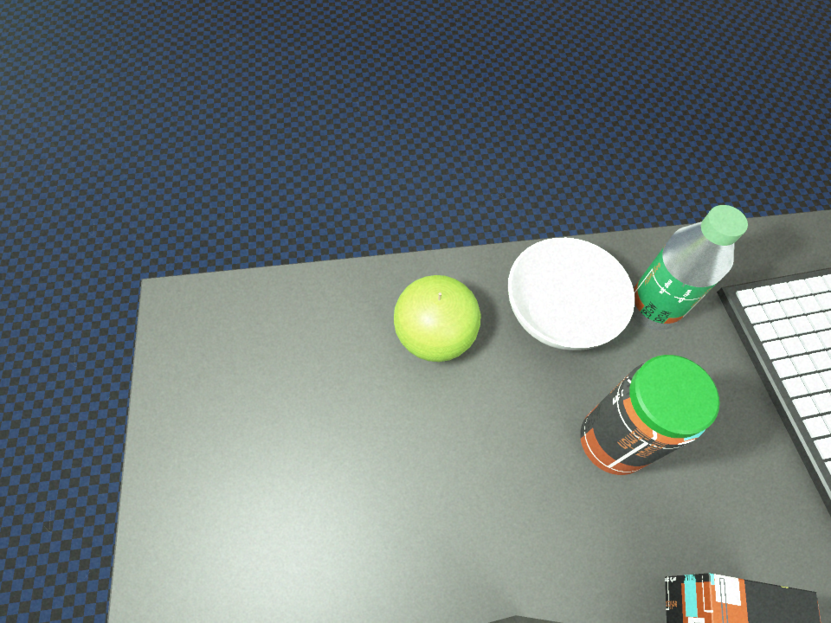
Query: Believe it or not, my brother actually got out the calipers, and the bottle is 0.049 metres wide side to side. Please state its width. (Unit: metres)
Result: 0.049 metres
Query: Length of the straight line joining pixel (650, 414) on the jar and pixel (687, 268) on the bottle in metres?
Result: about 0.144 metres
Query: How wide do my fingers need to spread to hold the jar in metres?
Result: about 0.056 metres
